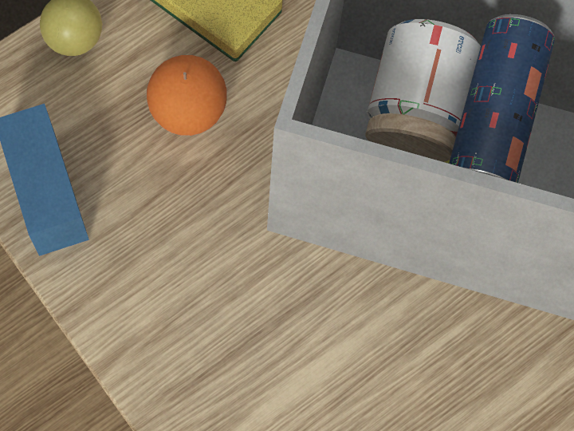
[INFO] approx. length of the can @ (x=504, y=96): 12.7 cm
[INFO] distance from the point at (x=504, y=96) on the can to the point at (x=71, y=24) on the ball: 39.7 cm
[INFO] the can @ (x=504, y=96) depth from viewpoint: 89.7 cm
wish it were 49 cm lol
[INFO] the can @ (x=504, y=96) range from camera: 89.7 cm
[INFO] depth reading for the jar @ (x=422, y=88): 91.8 cm
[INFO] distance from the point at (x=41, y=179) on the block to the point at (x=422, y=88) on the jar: 32.9 cm
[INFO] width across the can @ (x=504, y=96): 5.1 cm
